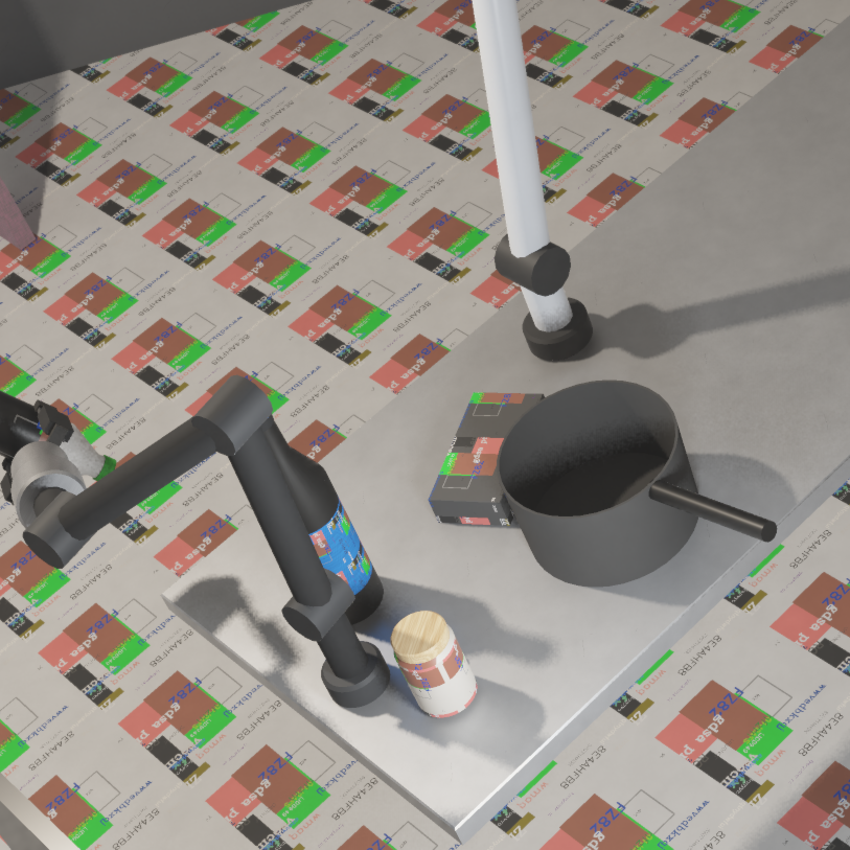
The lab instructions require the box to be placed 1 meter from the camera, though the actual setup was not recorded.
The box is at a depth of 2.6 meters.
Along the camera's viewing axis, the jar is 2.4 meters out.
